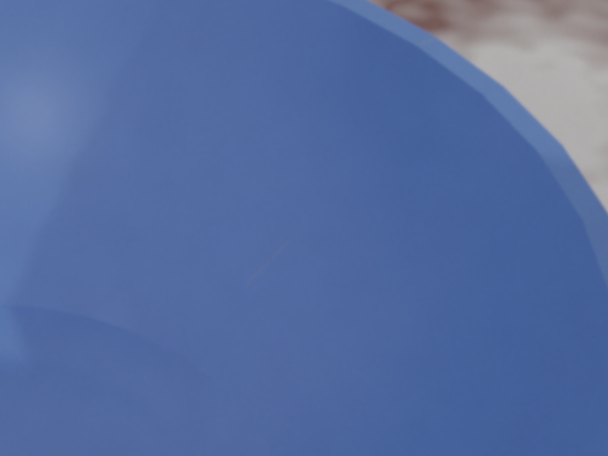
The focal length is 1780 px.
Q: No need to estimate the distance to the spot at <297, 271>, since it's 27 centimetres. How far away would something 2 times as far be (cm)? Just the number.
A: 54
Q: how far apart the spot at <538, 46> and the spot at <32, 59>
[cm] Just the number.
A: 11.5
